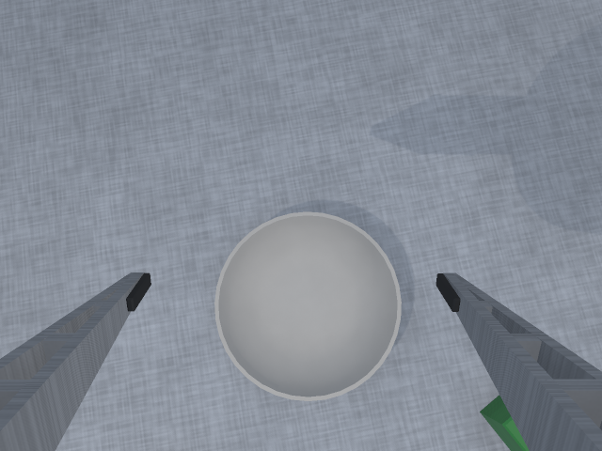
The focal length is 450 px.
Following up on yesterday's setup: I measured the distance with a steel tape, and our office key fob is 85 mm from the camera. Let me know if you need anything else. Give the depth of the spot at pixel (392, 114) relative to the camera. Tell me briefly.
Close to 412 mm.
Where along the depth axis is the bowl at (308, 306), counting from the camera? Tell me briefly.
It's roughly 376 mm from the lens.
